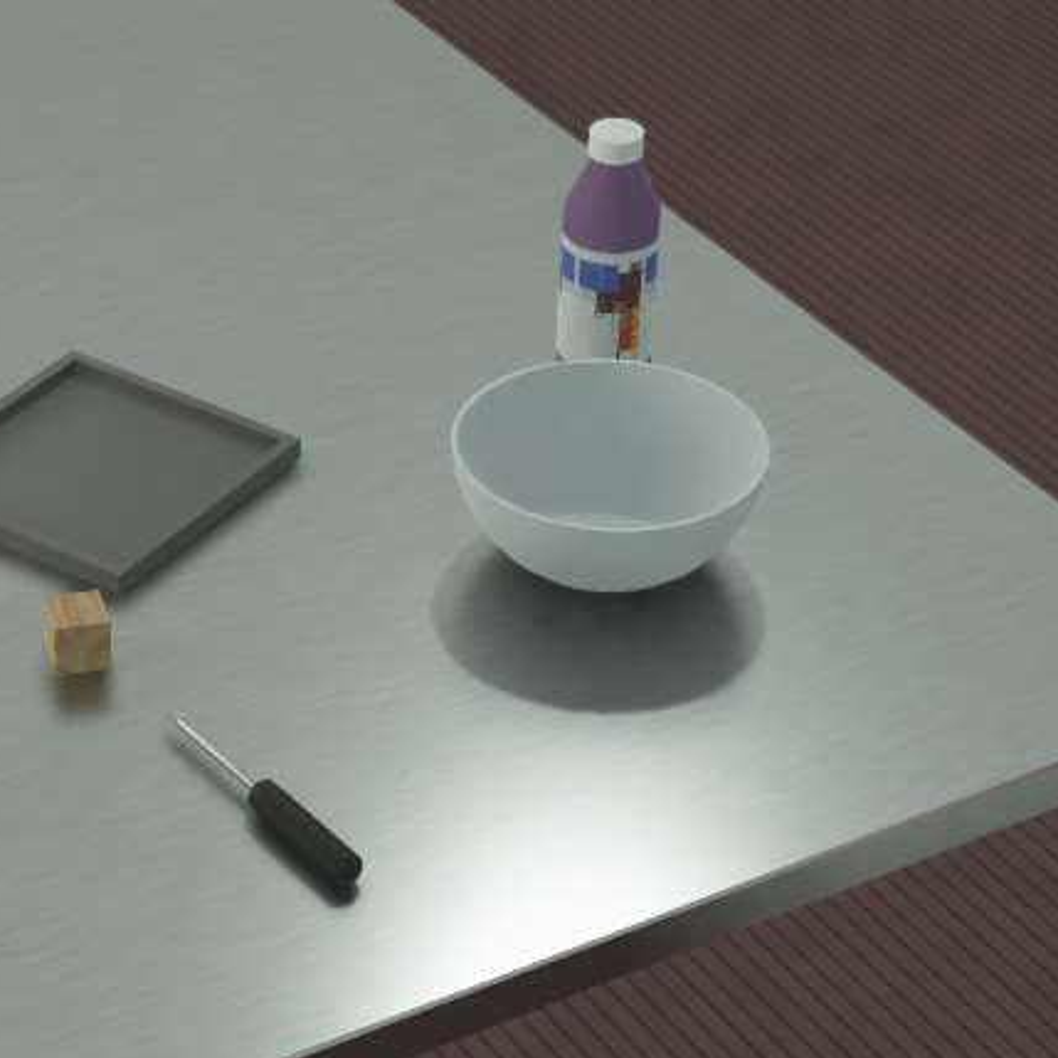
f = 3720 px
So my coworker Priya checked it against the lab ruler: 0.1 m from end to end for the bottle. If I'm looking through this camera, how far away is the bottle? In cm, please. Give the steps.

Physical size = 10.0 cm (given)
Edges: (603, 359), (617, 120)
Size in the image = √((617 - 603)² + (359 - 120)²) = 239 px
Depth = focal length × physical size / size in the image = 3720 × 10.0 / 239 = 155.6 cm
